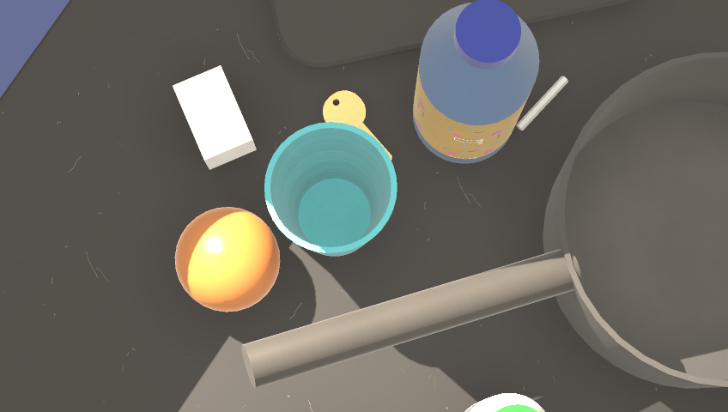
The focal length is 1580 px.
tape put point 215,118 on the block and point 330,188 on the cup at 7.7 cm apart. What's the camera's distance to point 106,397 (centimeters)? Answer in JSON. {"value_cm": 87.6}
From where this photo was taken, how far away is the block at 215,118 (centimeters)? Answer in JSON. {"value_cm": 86.7}
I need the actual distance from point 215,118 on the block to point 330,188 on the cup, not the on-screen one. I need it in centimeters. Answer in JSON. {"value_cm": 7.7}
